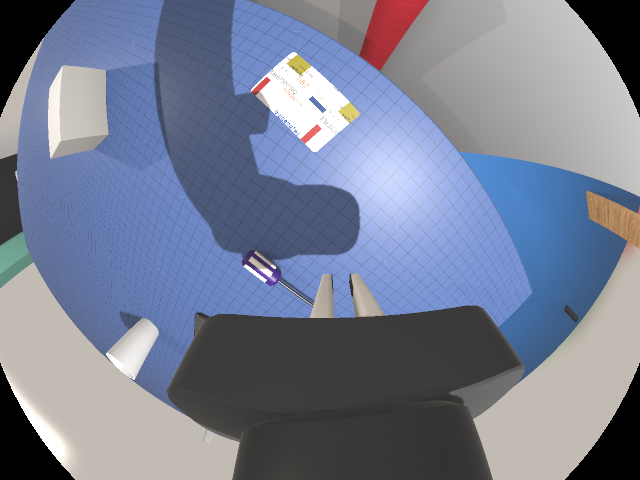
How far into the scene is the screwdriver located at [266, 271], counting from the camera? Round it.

About 20 cm.

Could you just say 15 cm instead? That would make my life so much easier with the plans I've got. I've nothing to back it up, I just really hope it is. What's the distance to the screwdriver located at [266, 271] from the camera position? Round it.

About 20 cm.

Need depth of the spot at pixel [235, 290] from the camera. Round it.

About 24 cm.

